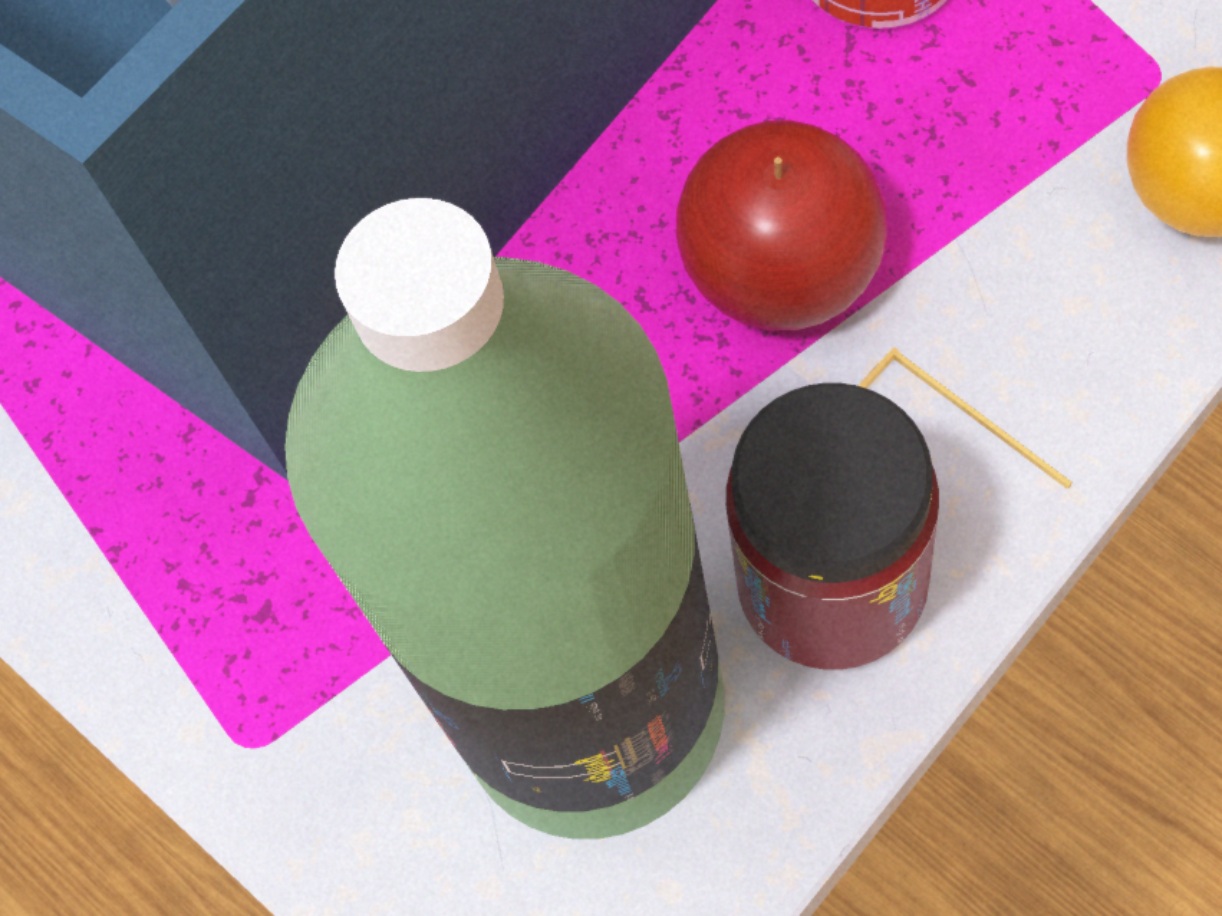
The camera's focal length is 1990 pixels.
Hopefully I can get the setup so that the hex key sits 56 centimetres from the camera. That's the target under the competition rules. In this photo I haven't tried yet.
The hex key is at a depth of 70 centimetres.
